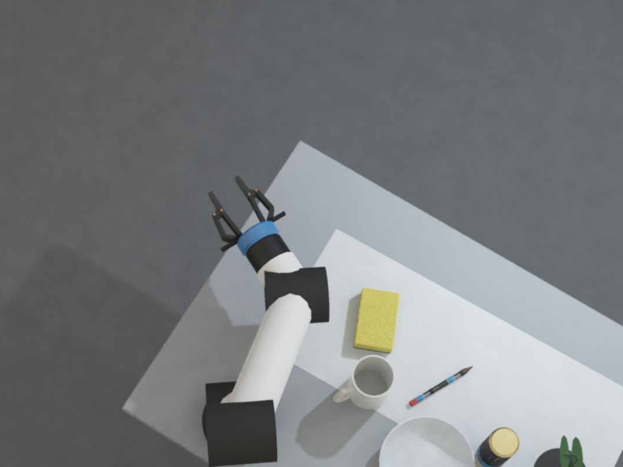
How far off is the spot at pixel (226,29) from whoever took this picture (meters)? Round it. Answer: 3.4 m
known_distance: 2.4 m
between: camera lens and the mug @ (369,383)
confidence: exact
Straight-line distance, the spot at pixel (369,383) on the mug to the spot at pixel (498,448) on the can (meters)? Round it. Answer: 0.3 m
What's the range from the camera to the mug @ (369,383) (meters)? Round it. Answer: 2.4 m
